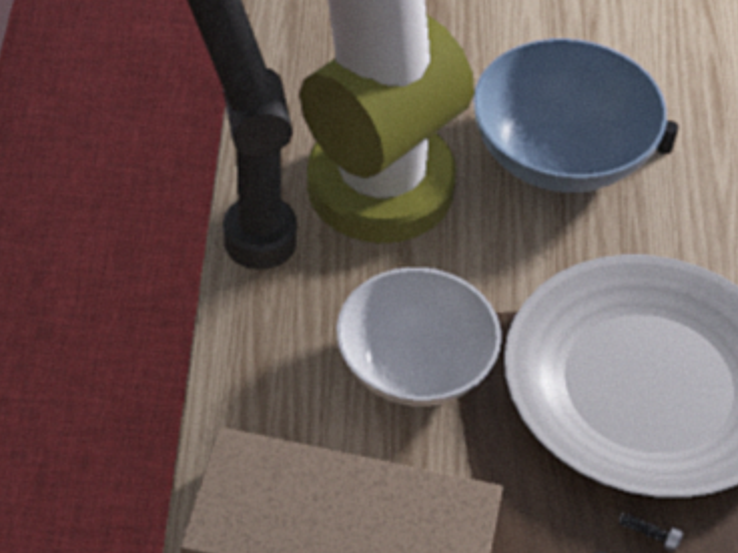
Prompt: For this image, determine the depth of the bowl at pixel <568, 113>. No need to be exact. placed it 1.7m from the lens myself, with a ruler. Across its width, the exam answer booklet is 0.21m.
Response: 1.7m

